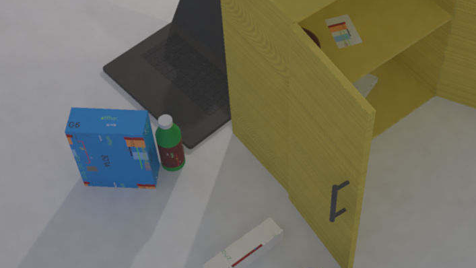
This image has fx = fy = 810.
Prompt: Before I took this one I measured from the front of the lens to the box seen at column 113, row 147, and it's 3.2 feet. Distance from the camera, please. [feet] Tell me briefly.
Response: The camera sees the box seen at column 113, row 147 at a depth of 3.2 feet.

